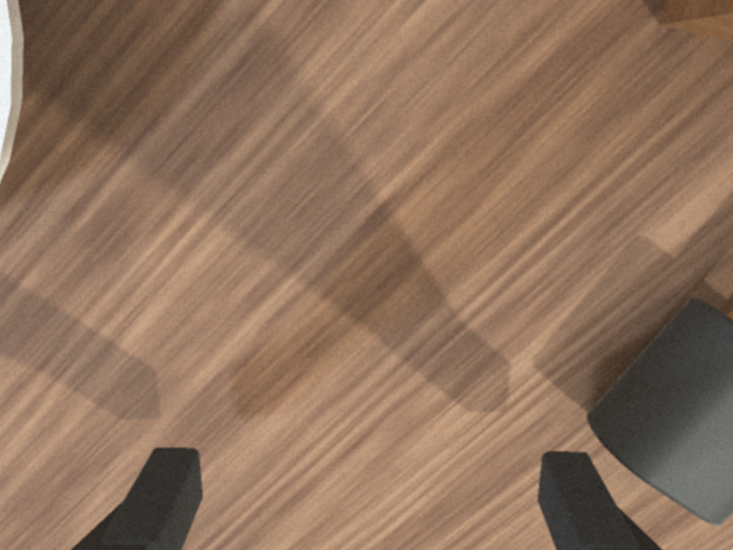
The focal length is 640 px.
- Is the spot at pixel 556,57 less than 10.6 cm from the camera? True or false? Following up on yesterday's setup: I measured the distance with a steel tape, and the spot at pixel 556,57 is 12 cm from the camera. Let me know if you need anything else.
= False.
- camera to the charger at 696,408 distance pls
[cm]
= 11.8
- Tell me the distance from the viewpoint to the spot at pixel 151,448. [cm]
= 14.3
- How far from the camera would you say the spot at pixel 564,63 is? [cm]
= 12
